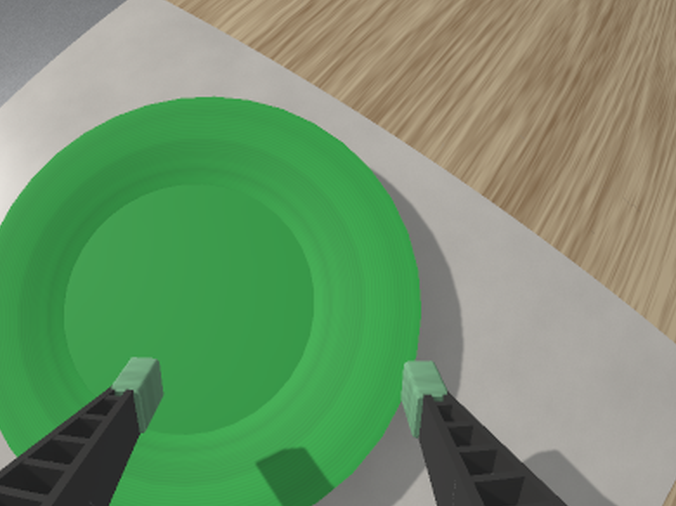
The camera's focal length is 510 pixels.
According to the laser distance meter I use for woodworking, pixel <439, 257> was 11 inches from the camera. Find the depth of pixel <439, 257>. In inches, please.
11 inches
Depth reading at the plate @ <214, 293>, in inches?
10 inches
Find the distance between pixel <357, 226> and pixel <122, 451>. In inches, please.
6 inches
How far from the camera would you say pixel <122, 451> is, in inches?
6 inches
